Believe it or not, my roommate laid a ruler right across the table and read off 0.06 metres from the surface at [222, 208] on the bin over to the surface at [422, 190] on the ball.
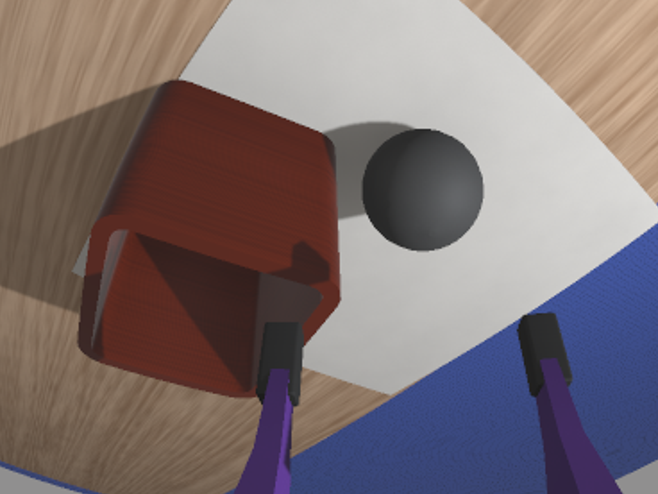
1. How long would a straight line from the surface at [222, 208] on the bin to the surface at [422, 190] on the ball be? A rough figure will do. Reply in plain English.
You said it's 0.06 metres.
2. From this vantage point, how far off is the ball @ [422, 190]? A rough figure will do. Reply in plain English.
The depth is 0.15 metres.
